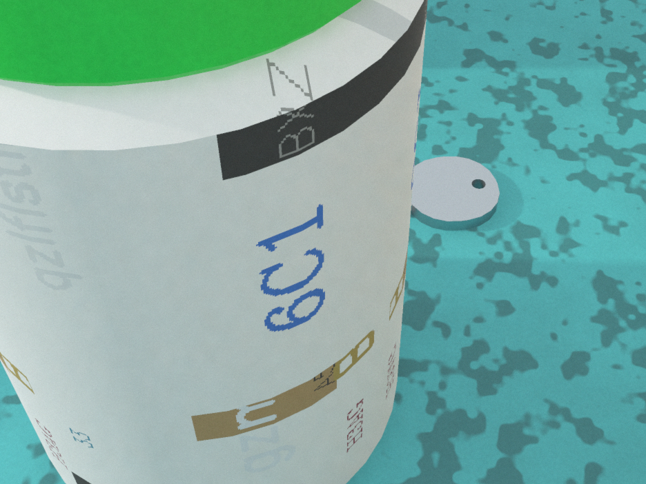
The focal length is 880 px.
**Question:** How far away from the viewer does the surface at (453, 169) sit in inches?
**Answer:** ~10 inches

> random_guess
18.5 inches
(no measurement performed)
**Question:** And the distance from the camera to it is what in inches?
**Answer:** ~10 inches

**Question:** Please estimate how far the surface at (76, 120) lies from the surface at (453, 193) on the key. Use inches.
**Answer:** ~6.4 inches

